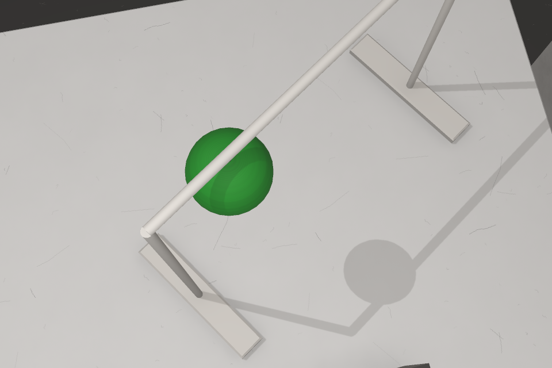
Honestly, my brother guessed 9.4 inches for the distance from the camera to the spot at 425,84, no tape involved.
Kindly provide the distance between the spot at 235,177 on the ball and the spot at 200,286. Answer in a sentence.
As the crow flies, the spot at 235,177 on the ball to the spot at 200,286 is 12.9 inches.
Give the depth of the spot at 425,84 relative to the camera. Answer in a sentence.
The spot at 425,84 sits 32.9 inches from the camera.
